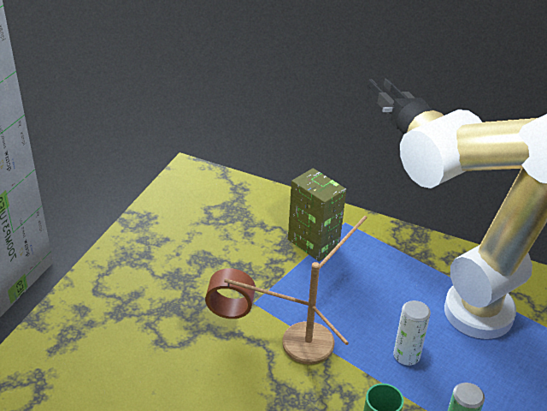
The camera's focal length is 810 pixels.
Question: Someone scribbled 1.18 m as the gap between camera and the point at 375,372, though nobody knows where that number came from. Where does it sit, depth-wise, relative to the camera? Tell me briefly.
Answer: 1.56 m, roughly.

